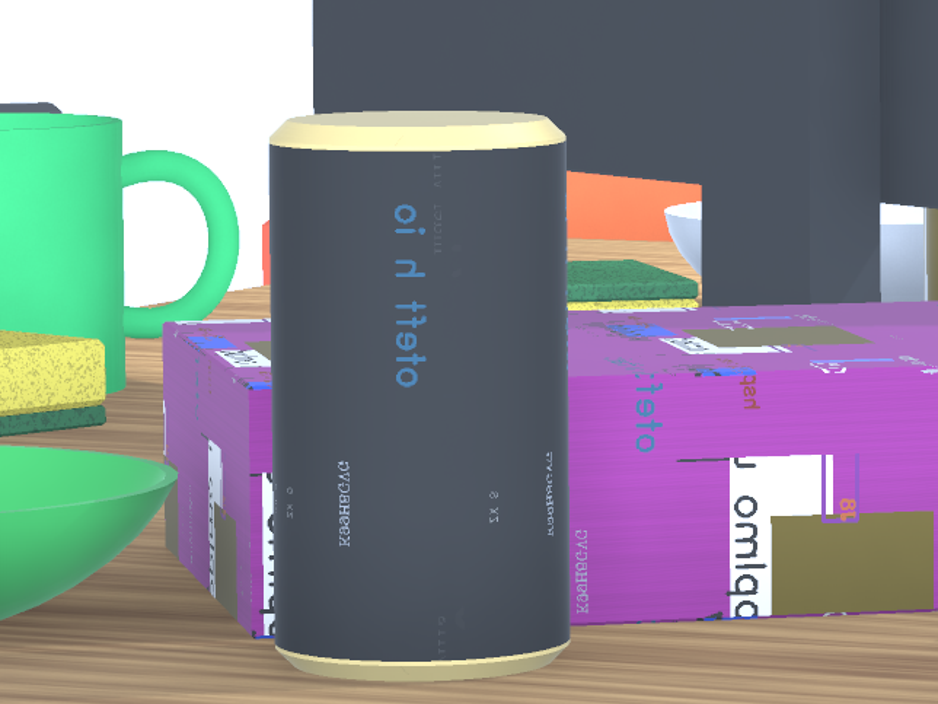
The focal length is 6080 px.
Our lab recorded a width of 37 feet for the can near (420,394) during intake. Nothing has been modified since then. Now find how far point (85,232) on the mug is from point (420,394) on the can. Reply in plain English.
Around 2 feet, point to point.
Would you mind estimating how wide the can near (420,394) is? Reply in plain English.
It looks closer to 0.2 feet, so I'd double-check that 37 feet.
